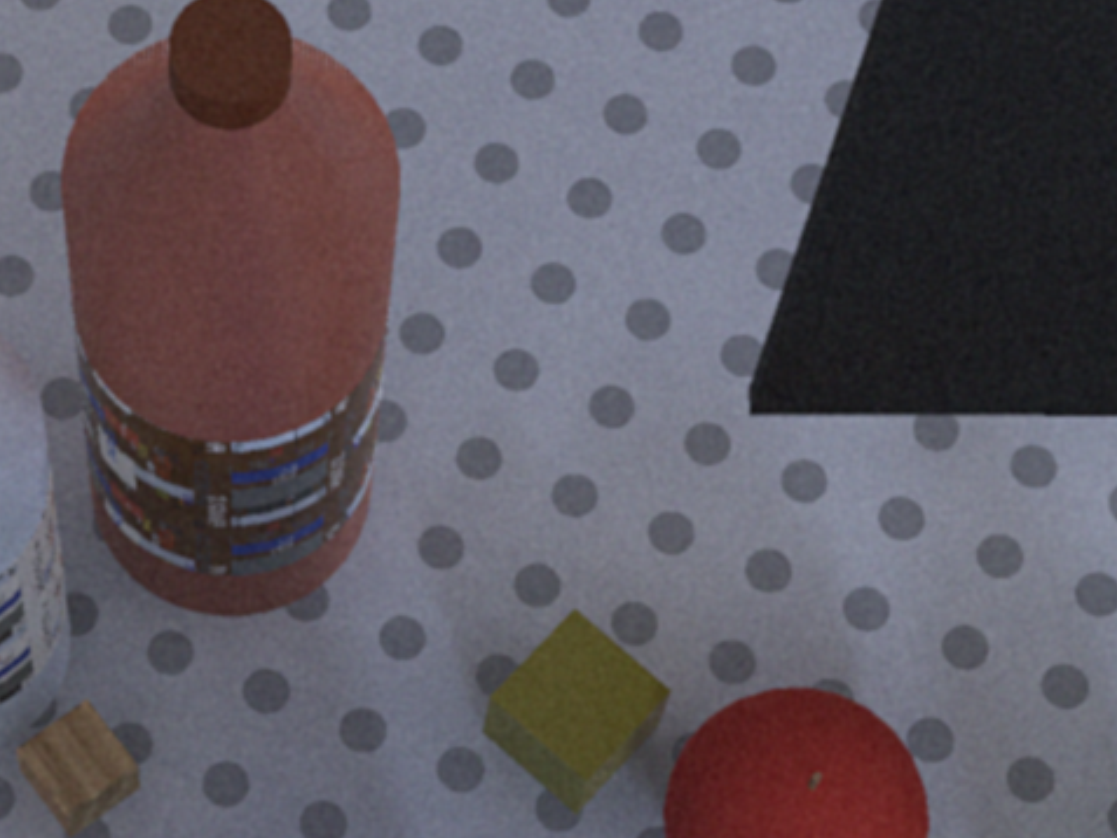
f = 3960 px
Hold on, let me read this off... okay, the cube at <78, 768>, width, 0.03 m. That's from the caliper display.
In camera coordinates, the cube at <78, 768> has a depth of 1.27 m.
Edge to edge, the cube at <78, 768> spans 0.03 m.
